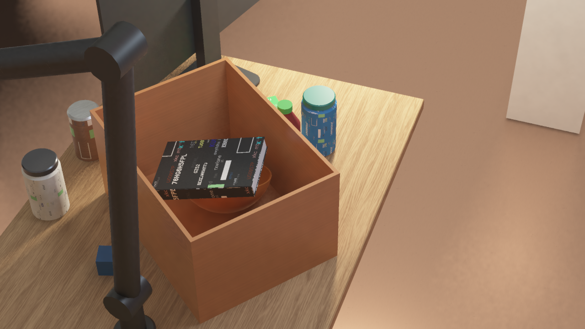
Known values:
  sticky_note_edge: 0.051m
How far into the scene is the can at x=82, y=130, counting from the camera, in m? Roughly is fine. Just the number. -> 2.1
